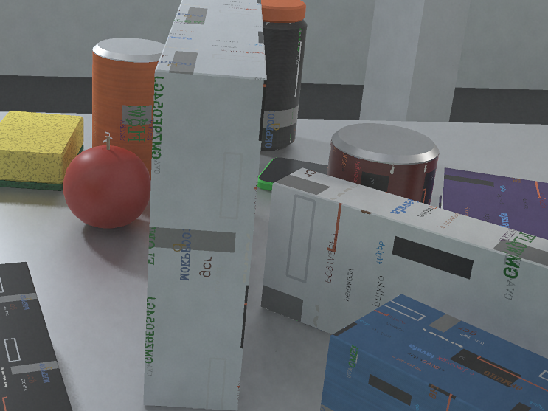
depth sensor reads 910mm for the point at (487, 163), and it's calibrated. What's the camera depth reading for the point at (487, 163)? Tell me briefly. According to the information above, 910mm.
